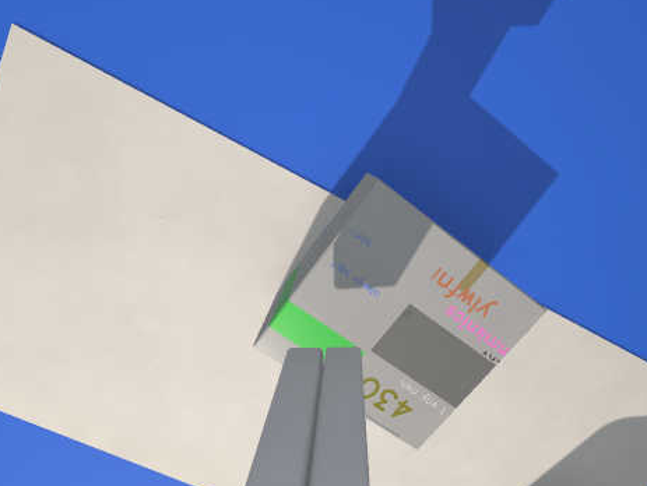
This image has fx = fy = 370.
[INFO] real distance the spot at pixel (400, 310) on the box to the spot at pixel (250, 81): 0.145 metres
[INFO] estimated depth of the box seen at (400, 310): 0.156 metres
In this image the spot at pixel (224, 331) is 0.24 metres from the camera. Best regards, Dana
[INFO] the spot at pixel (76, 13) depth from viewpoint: 0.203 metres
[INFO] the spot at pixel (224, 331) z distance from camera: 0.24 metres
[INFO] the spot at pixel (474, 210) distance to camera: 0.216 metres
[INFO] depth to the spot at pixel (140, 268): 0.233 metres
